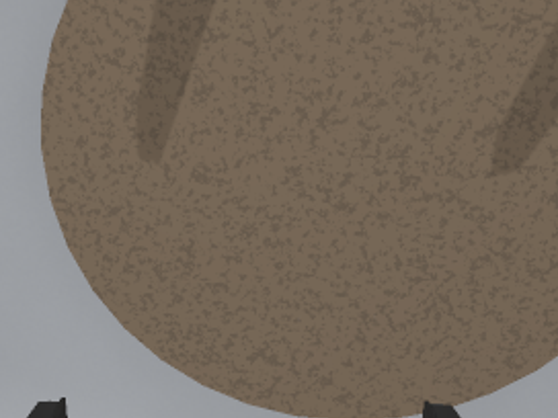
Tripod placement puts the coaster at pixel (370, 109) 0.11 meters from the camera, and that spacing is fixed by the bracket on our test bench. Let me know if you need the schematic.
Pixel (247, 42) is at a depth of 0.106 meters.
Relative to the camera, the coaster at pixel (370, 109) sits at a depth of 0.11 meters.
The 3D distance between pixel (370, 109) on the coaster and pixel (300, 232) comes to 0.02 meters.
